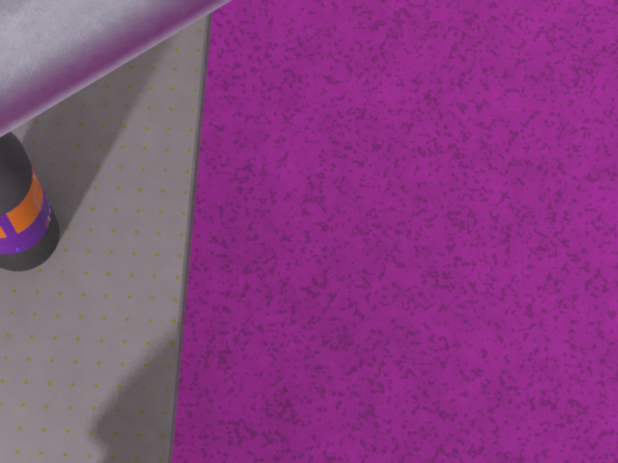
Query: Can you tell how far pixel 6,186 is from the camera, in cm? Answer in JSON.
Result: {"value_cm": 98.6}
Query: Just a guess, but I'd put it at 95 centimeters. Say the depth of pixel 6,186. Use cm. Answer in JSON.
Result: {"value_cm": 98.6}
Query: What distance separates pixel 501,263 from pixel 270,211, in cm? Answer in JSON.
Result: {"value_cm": 31.6}
